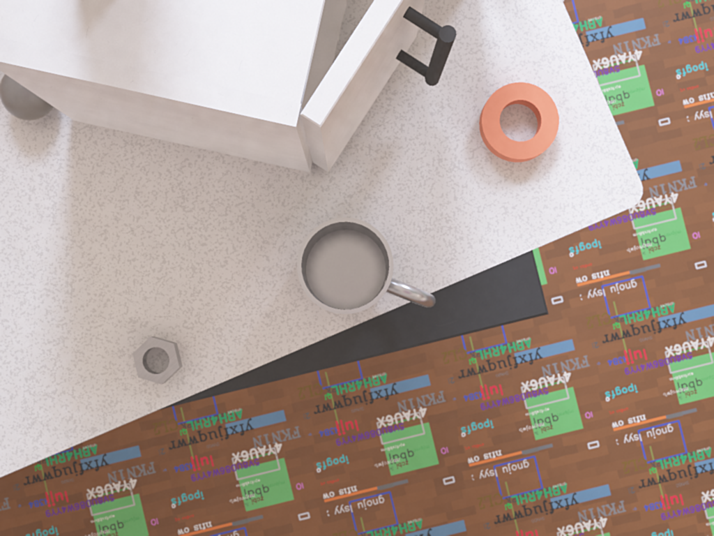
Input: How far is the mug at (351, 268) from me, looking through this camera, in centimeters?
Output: Roughly 90.4cm.
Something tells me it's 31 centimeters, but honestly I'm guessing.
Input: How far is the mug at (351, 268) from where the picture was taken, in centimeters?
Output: Around 90.4cm.
